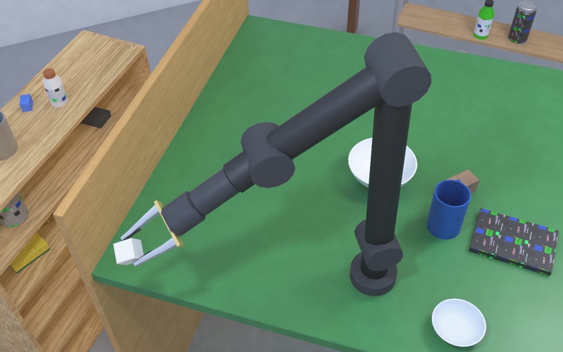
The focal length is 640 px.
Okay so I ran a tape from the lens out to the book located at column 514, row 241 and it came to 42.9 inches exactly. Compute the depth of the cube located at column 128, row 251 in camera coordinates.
33.2 inches
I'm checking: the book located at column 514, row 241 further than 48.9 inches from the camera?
no
